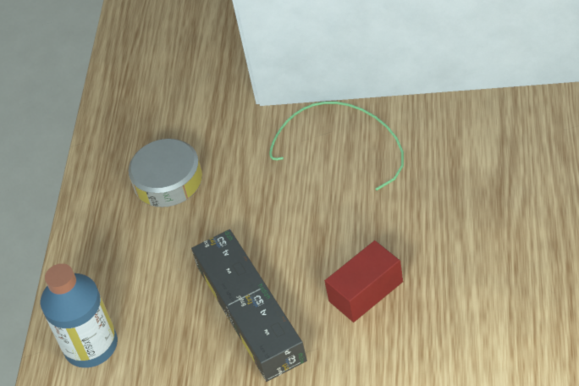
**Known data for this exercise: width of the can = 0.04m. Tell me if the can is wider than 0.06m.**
No.

